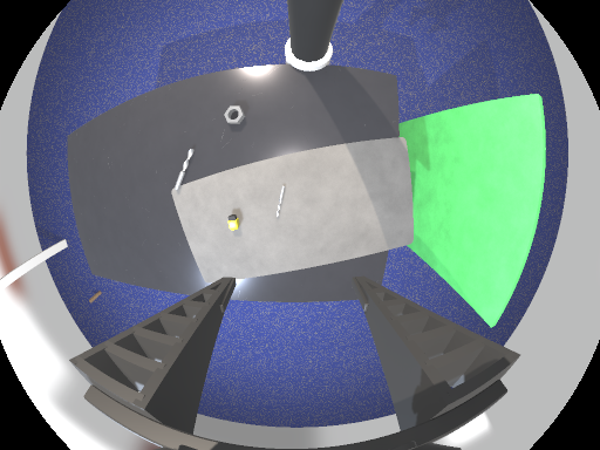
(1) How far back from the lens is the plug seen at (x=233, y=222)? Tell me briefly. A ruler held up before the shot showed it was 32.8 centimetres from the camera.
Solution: The stated value is 32.8 centimetres.
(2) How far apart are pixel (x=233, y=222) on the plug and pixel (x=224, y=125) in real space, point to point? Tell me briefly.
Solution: It comes to 16.7 centimetres.
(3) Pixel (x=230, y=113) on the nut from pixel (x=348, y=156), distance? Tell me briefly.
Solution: I get 21 centimetres.
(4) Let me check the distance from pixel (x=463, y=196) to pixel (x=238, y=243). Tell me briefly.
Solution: Straight line: 54 centimetres.
